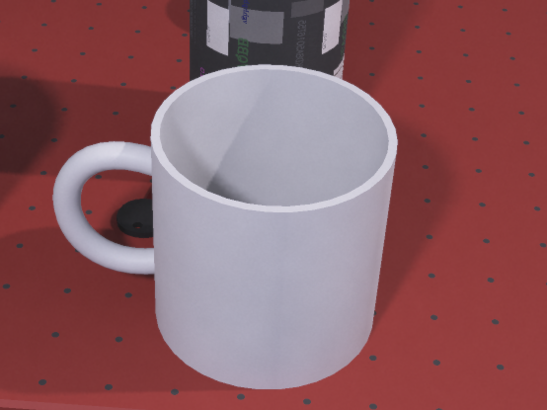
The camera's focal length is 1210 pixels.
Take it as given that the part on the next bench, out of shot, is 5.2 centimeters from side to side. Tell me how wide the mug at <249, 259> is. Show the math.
Distance from the camera ≈ 42.9 cm
Opposite edges: (53, 197), (383, 243)
Apparent span = √((383 − 53)² + (243 − 197)²) = 333 px
Real span = distance from the camera × apparent span / focal length = 42.9 × 333 / 1210 = 11.8 cm
